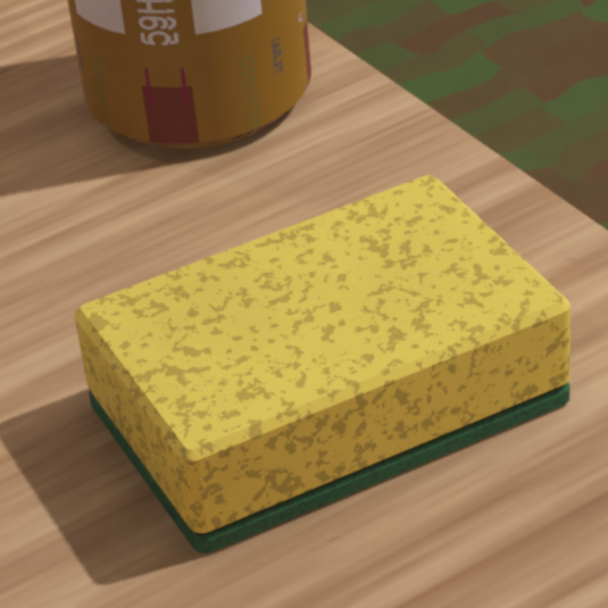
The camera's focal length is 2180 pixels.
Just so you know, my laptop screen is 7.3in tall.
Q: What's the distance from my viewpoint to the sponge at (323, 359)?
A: Around 21.2in.
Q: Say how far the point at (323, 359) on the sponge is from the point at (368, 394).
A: Around 0.6in.
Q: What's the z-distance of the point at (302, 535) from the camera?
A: Around 21.2in.
